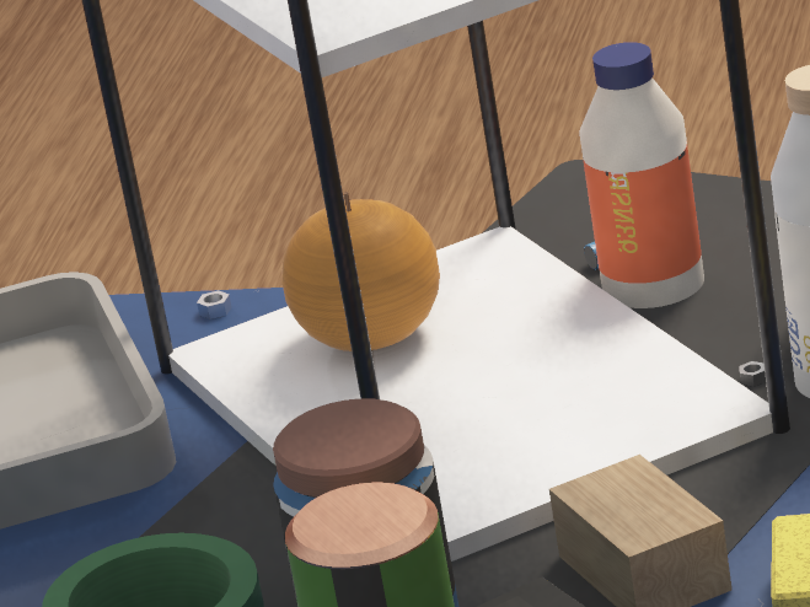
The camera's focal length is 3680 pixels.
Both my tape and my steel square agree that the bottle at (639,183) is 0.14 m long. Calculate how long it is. 0.14 m
